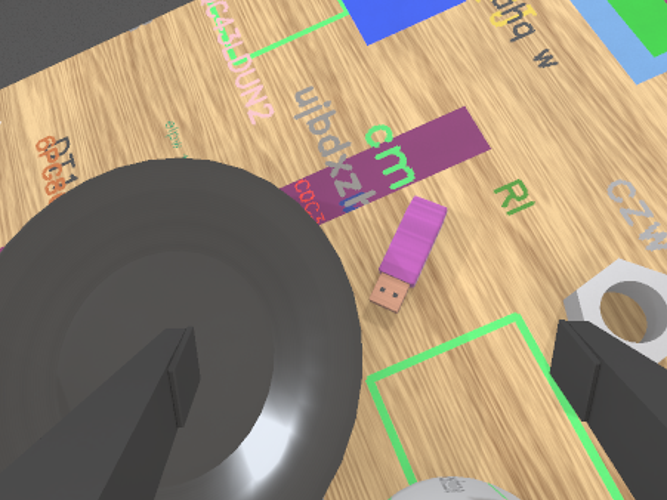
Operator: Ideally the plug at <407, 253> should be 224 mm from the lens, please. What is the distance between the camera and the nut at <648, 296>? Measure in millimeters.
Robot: 181 mm.
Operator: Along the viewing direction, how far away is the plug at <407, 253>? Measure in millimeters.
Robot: 201 mm.
